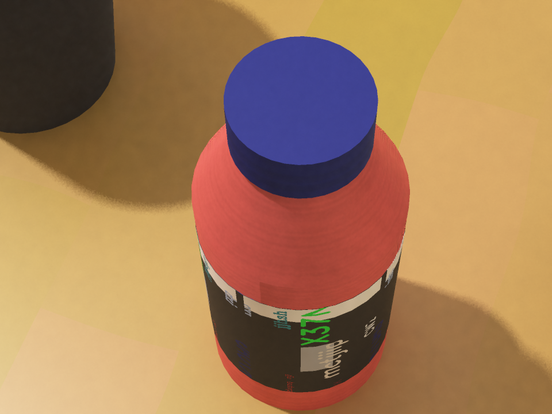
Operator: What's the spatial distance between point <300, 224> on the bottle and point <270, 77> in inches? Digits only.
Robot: 1.2
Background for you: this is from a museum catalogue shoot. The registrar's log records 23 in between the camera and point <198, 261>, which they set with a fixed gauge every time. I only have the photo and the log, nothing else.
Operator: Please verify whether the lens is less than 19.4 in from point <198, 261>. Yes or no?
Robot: no
